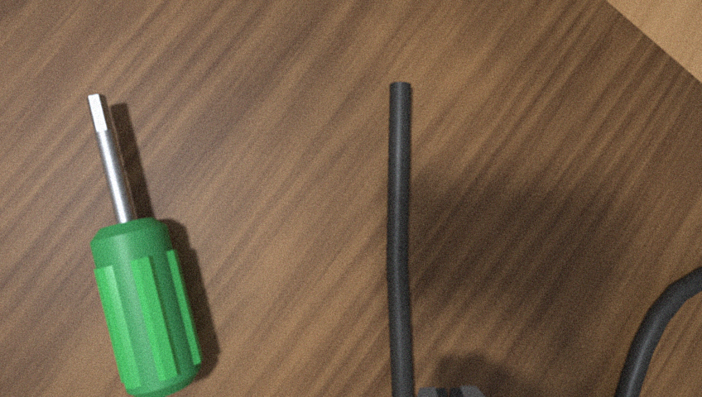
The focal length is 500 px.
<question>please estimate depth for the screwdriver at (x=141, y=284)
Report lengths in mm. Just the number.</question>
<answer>125</answer>
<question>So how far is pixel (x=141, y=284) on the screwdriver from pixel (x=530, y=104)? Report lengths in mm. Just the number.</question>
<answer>132</answer>
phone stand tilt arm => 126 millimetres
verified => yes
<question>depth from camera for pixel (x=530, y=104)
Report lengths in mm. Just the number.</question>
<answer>168</answer>
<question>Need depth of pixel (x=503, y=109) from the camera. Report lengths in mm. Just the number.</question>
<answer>166</answer>
